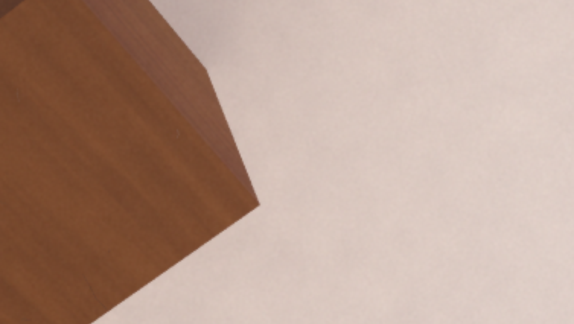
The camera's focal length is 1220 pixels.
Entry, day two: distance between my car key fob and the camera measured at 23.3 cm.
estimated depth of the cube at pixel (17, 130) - 20.6 cm
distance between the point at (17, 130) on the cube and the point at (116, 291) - 3.9 cm
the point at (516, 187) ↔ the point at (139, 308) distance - 10 cm
